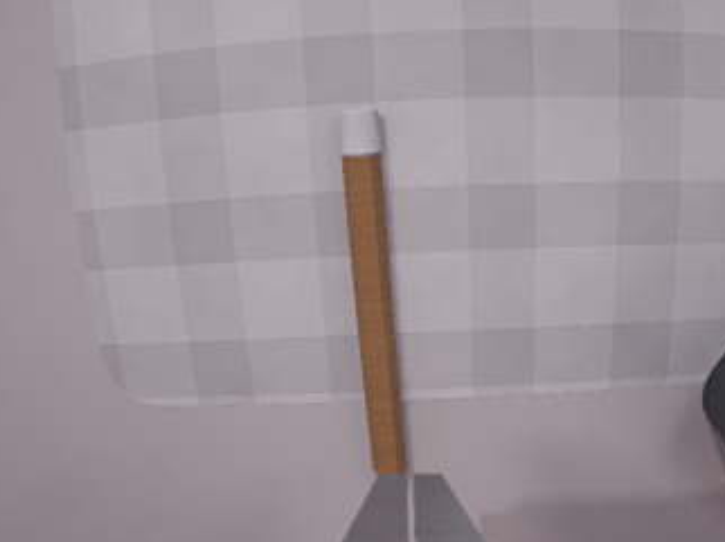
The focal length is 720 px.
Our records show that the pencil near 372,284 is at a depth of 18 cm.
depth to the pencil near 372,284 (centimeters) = 18
